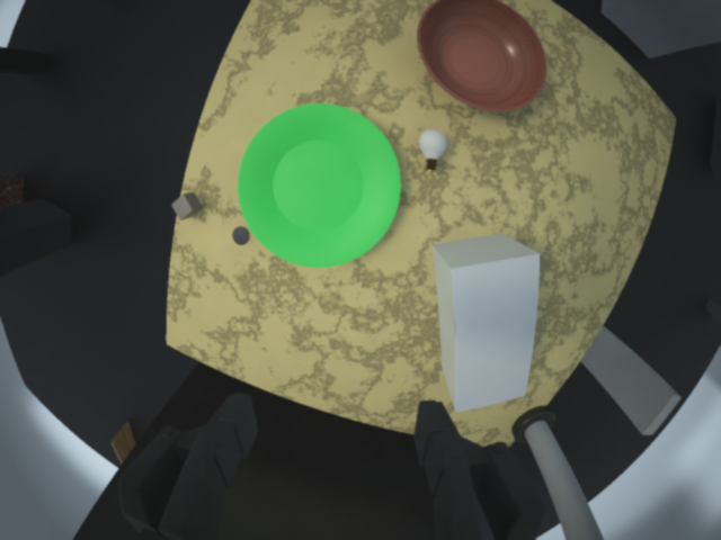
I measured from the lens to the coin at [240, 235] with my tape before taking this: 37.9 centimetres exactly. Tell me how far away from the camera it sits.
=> 37.9 centimetres
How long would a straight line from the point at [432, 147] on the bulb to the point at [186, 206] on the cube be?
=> approximately 32.6 centimetres
